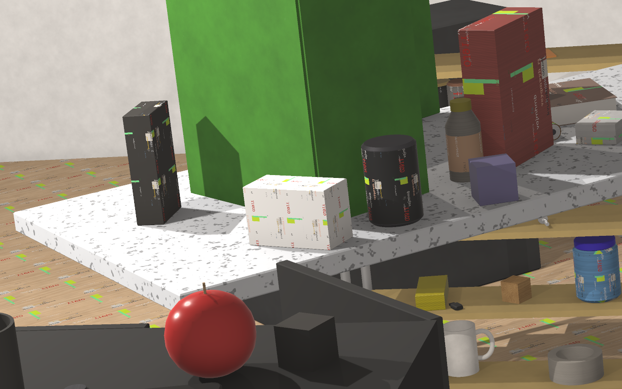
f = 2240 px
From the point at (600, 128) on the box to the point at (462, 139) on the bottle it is 0.25 metres.
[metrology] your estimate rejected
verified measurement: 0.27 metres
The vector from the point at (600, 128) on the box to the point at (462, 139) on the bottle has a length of 0.27 metres.
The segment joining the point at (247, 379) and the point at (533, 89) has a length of 1.45 metres.
